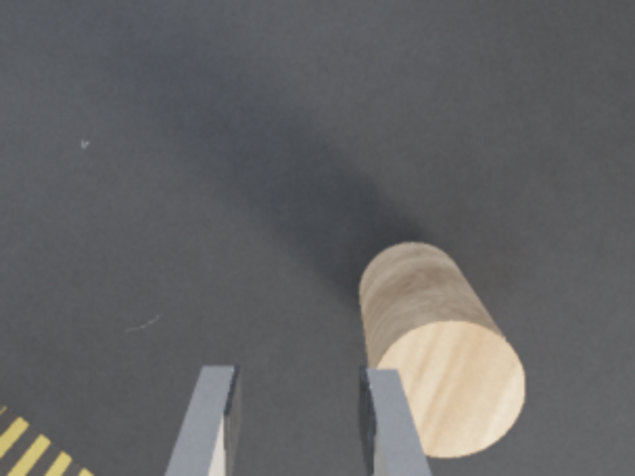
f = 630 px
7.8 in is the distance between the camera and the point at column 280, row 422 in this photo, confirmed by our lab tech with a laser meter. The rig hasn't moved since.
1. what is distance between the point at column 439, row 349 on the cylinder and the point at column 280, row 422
3.5 in
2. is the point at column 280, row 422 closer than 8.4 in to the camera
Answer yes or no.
yes
